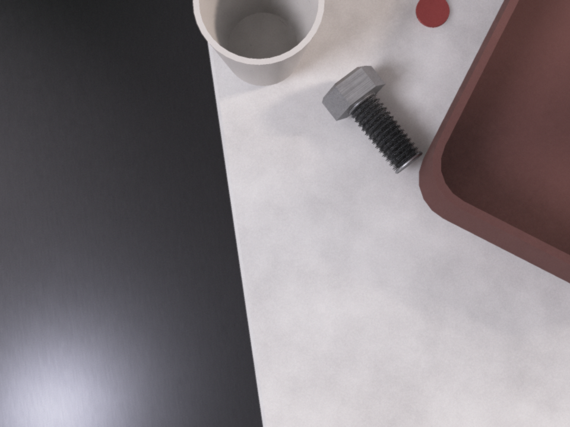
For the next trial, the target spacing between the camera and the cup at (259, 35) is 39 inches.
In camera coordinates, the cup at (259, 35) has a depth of 20.3 inches.
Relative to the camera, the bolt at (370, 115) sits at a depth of 19.4 inches.
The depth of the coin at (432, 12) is 20.5 inches.
